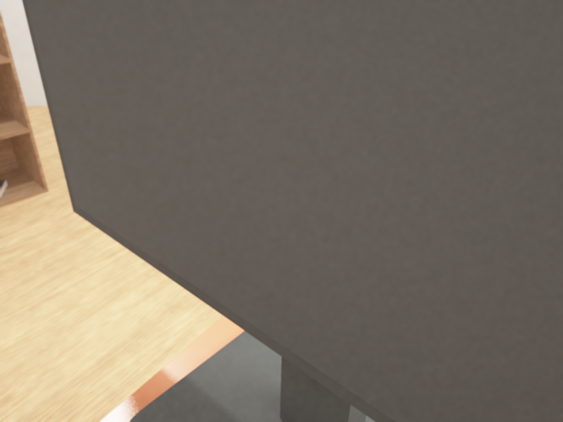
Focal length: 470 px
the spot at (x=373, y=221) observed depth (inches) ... 8.1
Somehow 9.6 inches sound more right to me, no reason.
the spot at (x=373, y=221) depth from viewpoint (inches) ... 8.1
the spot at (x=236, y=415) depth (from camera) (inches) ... 13.7
